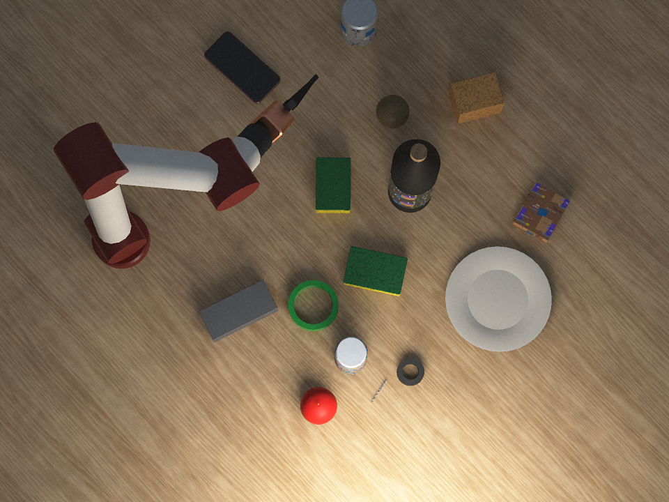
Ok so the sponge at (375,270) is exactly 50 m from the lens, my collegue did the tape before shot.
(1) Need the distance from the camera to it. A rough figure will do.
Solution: I think there's been a mix-up: it looks like 2.9 m, not 50 m.
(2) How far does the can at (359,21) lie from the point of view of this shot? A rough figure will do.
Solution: About 2.9 m.
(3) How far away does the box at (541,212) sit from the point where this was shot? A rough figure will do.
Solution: About 2.9 m.
